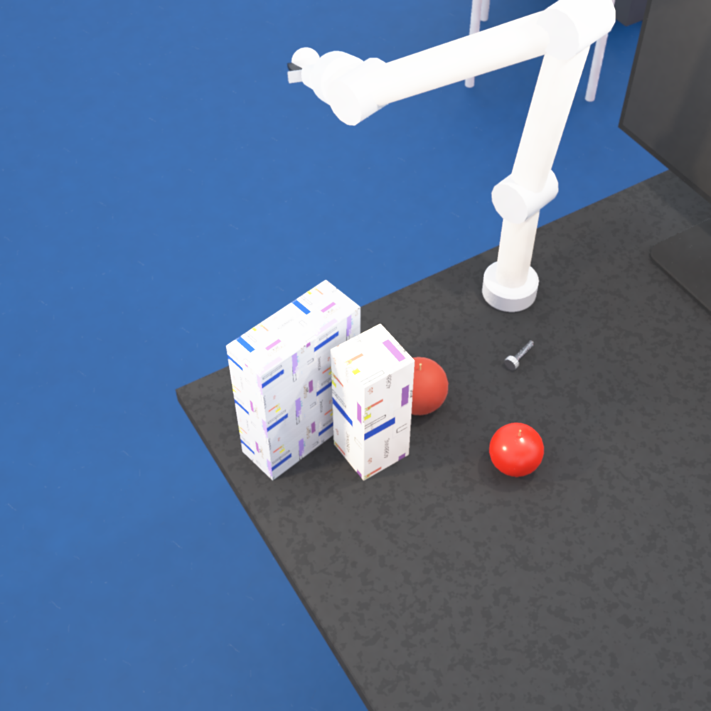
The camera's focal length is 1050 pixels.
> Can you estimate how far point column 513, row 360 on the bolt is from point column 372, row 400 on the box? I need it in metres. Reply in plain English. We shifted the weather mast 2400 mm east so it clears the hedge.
That's roughly 0.299 meters.
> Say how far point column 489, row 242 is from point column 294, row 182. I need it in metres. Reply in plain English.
Somewhere around 0.601 meters.
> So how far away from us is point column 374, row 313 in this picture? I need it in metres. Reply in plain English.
Looks like 1.519 meters.
